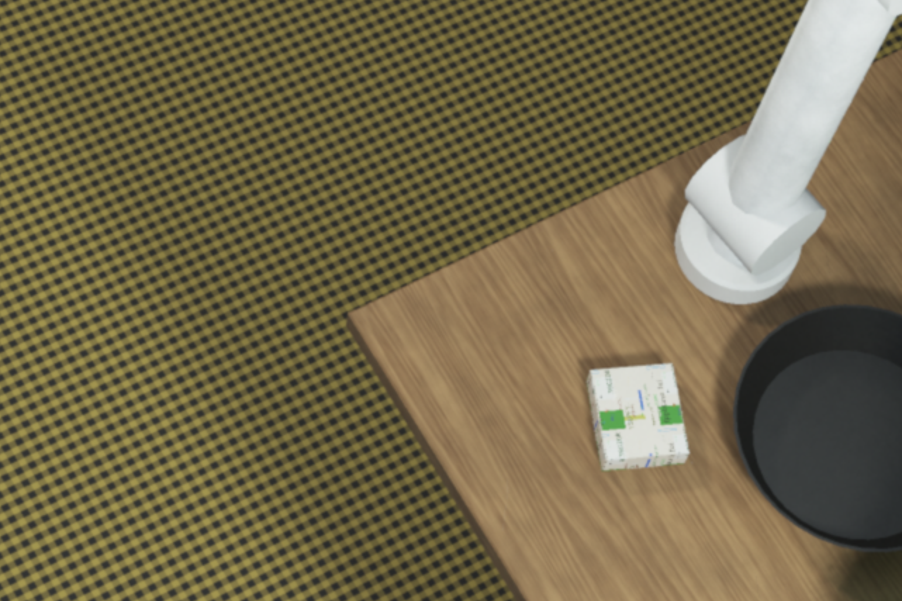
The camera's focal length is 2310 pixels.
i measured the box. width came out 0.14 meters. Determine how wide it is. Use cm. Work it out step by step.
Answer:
Real span = 14.0 cm (as stated)
No estimate is needed, so the answer is 14.0 cm.
